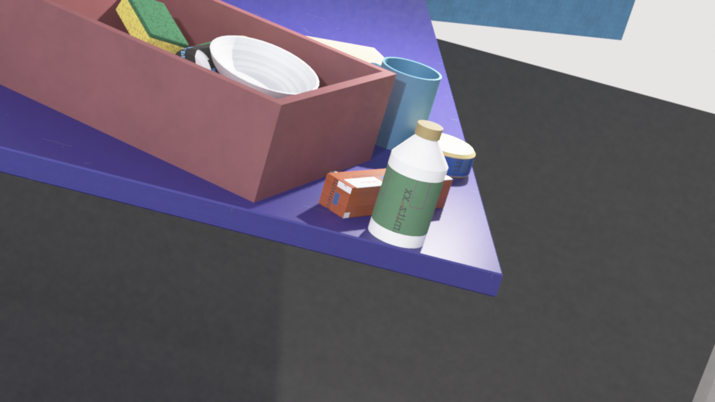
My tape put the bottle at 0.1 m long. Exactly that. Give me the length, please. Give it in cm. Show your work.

Physical span = 10.0 cm, as given
So the length is 10.0 cm.
